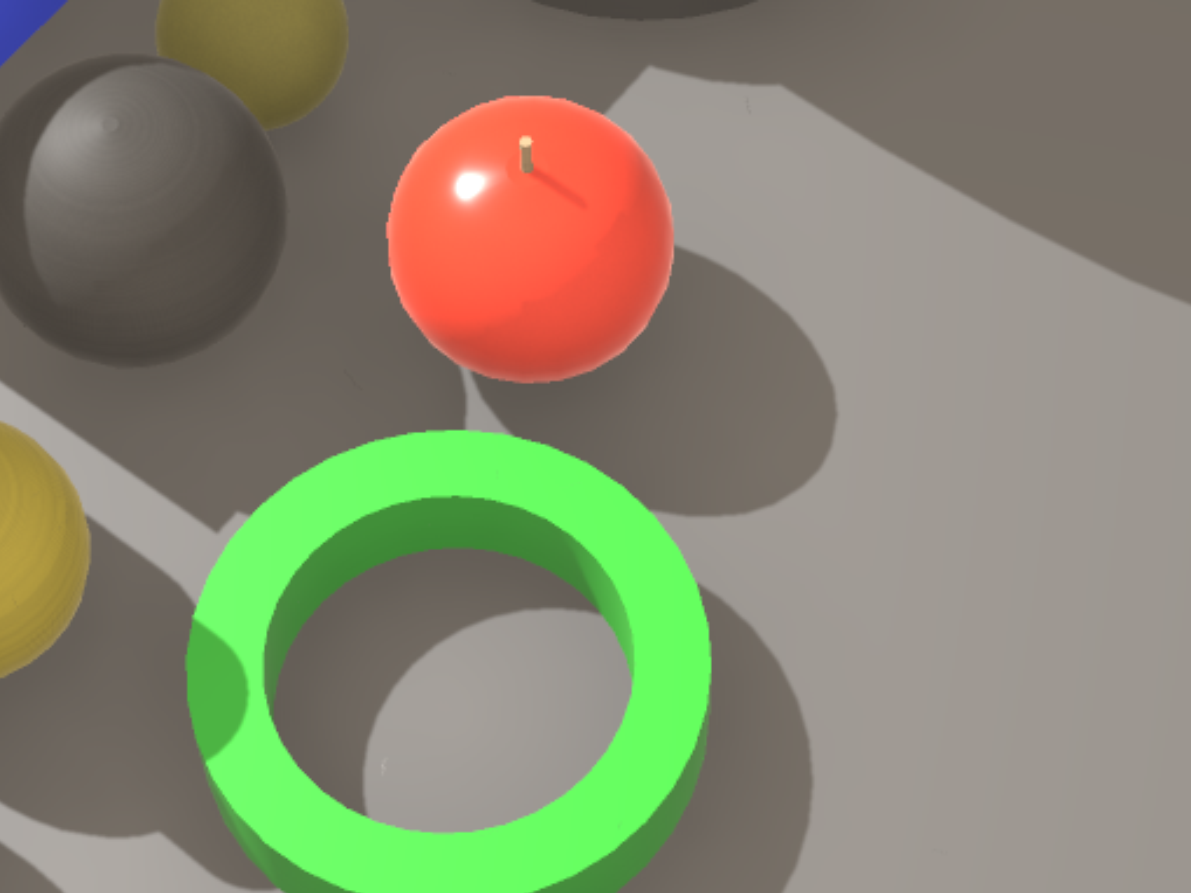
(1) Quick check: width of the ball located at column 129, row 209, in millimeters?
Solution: 65
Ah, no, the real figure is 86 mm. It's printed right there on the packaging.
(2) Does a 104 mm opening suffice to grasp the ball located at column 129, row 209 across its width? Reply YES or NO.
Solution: YES
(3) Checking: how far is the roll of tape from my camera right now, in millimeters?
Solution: 1012
